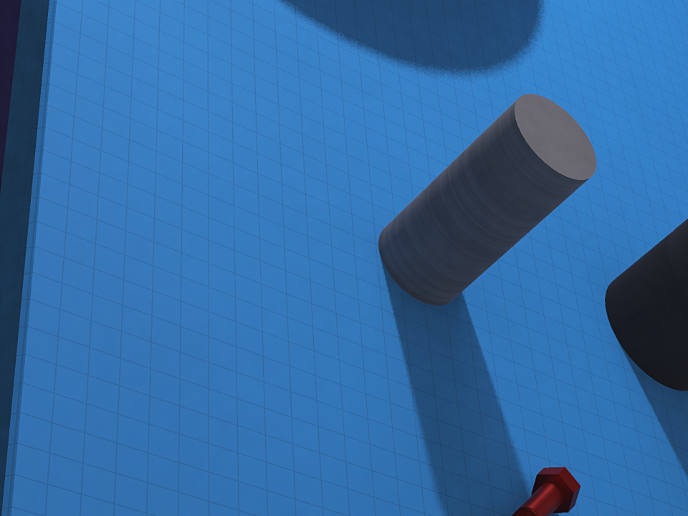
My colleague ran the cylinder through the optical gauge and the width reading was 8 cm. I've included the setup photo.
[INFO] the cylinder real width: 8 cm.
